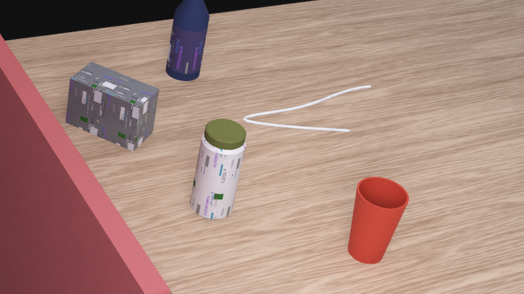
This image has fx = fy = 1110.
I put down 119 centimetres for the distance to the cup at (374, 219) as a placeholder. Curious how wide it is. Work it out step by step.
Depth ≈ 153.2 cm
Opposite edges: (353, 211), (395, 230)
Apparent size = √((395 - 353)² + (230 - 211)²) = 46 px
Actual size = depth × apparent size / focal length = 153.2 × 46 / 1110 = 6.3 cm
